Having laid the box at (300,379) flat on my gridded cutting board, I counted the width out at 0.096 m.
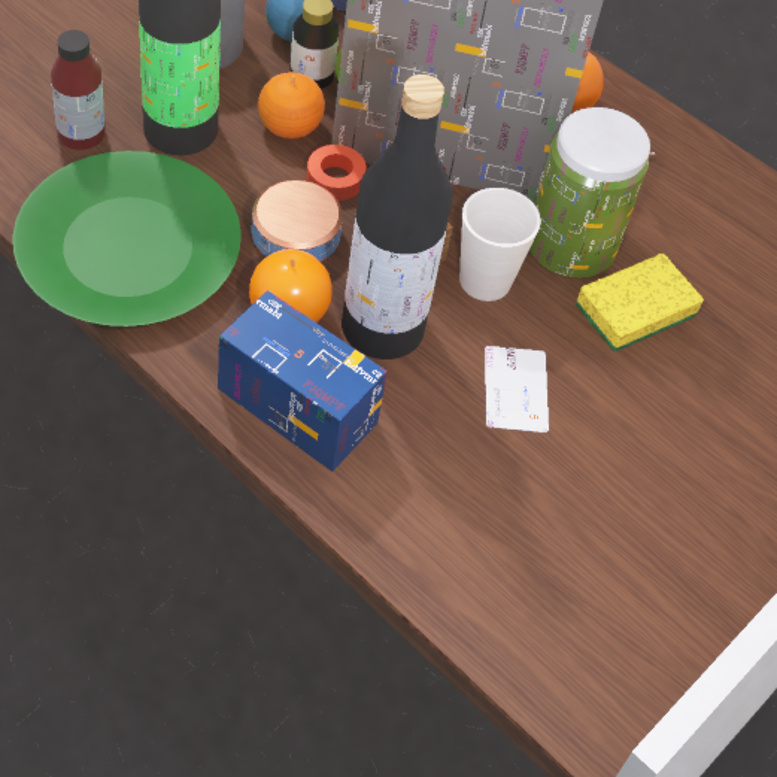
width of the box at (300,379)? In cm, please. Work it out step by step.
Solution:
True span = 9.6 cm (given)
So the width is 9.6 cm.
